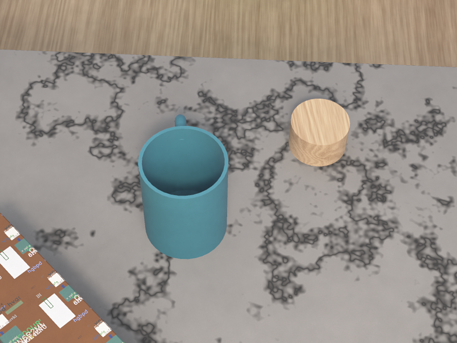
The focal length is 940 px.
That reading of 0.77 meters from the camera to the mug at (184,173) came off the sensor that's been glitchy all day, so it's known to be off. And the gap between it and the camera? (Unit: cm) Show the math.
Physical size: about 7.2 cm
Opposite edges: (140, 186), (227, 186)
Apparent size = 227 - 140 = 87 px
Distance from the camera = focal length * physical size / apparent size = 940 * 7.2 / 87 = 77.8 cm
